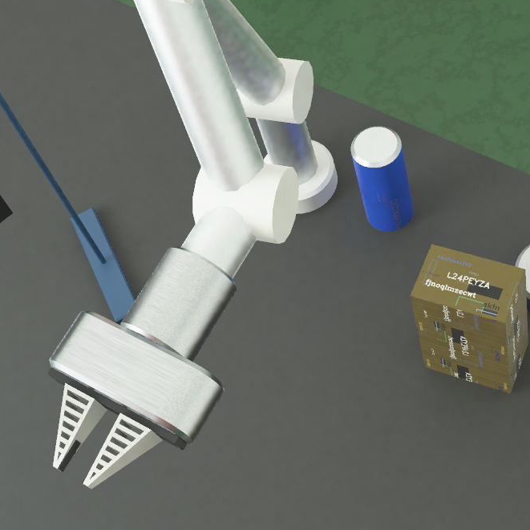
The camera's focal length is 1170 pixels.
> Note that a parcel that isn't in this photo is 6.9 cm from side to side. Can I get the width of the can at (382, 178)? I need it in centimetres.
5.2
